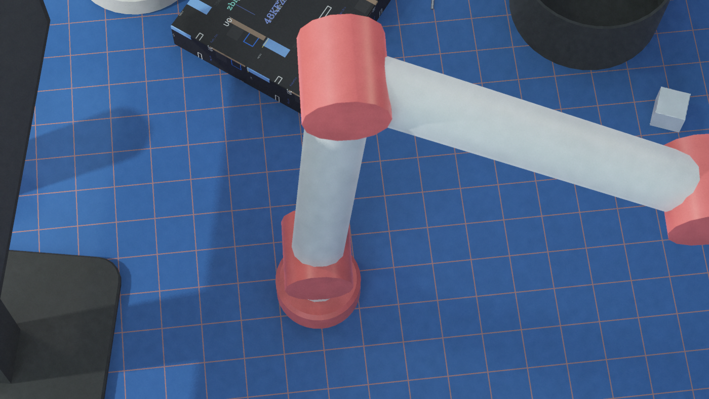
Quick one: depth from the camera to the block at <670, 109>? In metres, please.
1.53
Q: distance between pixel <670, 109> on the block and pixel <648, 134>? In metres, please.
0.04
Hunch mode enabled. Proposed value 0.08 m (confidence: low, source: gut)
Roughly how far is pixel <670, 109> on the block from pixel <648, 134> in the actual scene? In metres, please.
0.04
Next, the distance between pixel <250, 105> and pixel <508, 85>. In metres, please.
0.27
